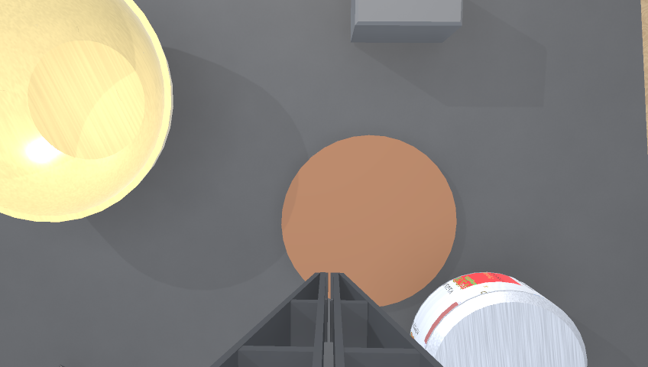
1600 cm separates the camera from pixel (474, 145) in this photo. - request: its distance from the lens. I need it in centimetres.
That 1600 cm doesn't fit this picture. I'd estimate 20.4 cm.
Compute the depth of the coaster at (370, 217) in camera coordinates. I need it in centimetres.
20.5 cm
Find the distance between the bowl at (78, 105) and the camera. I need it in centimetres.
19.8 cm
